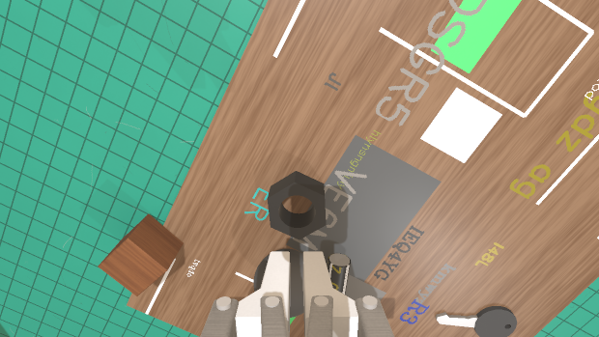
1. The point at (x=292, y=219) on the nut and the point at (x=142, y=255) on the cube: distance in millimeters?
88 millimeters
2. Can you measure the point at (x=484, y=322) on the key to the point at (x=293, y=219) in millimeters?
150 millimeters
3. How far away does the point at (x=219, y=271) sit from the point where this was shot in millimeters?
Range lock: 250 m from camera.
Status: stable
That 250 m doesn't fit this picture. I'd estimate 246 millimeters.
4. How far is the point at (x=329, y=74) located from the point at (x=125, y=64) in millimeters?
111 millimeters
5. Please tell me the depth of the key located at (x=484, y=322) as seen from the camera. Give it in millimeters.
249 millimeters
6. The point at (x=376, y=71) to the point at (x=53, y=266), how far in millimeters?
248 millimeters
